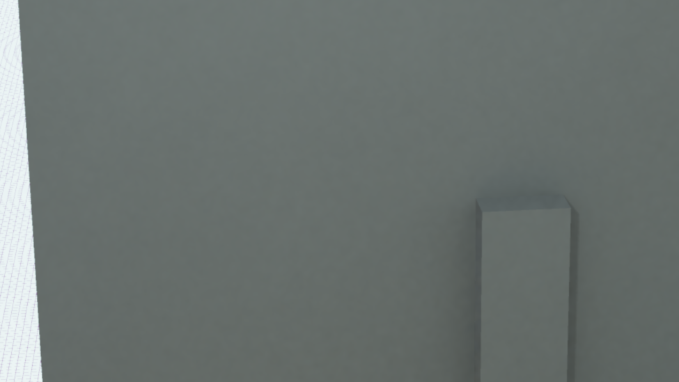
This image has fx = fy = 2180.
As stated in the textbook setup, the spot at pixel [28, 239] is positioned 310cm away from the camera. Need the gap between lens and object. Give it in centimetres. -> 310
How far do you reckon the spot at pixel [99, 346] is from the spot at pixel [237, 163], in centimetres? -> 11
